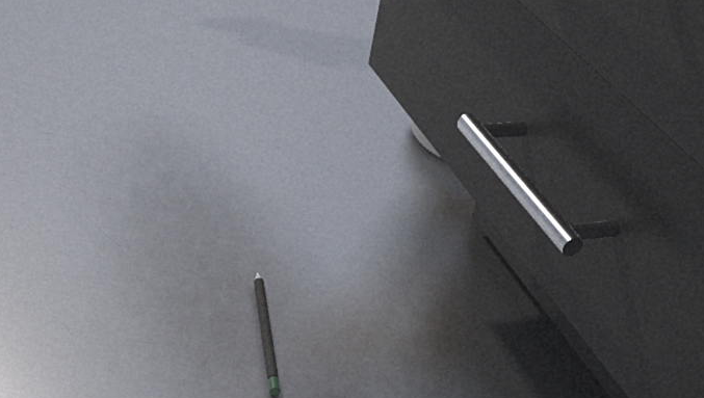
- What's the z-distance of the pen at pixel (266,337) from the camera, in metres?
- The depth is 0.721 metres.
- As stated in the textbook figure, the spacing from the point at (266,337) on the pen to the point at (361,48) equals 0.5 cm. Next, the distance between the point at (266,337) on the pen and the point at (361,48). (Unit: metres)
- About 0.502 metres, going by the photo. Is 0.5 cm a typo?
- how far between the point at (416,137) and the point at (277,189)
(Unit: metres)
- Somewhere around 0.169 metres.
